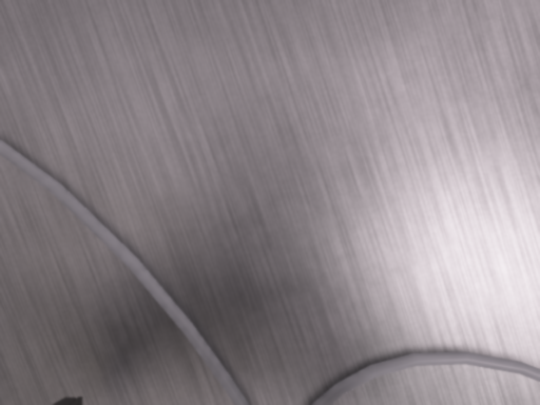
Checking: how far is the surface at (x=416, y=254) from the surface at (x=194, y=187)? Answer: 0.064 meters.
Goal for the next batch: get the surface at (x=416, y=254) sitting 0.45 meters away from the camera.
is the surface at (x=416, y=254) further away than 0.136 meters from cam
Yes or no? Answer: No.
